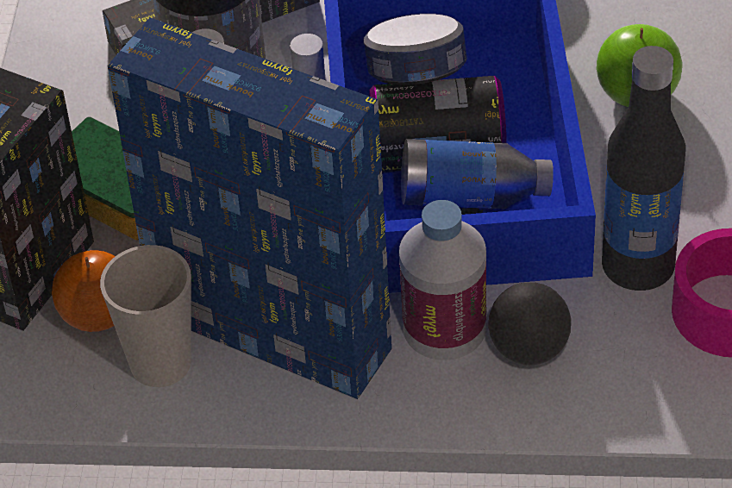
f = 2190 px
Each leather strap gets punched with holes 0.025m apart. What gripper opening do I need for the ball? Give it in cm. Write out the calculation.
Depth ≈ 169.5 cm
Edges: (489, 323), (570, 323)
Span in pixels = 570 - 489 = 81 px
Actual span = depth × span in pixels / focal length = 169.5 × 81 / 2190 = 6.3 cm
